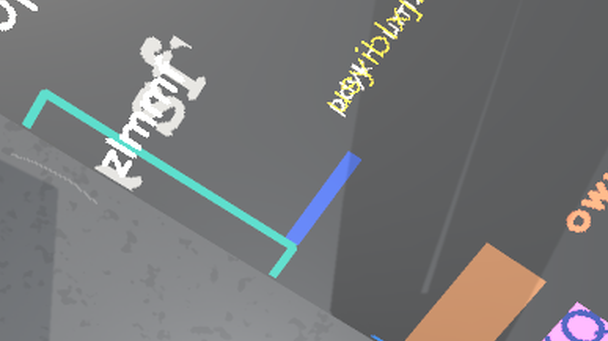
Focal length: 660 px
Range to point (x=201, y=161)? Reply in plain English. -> It's 0.102 metres away.
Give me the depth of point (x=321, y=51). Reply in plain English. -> The camera is 0.094 metres from point (x=321, y=51).
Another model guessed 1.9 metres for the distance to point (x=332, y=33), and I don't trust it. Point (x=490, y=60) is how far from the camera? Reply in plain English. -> It's roughly 0.092 metres from the lens.
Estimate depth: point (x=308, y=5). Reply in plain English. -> Somewhere near 0.092 metres.
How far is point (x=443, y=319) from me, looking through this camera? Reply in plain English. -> About 0.107 metres from the camera.
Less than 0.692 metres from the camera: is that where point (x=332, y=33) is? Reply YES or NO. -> YES
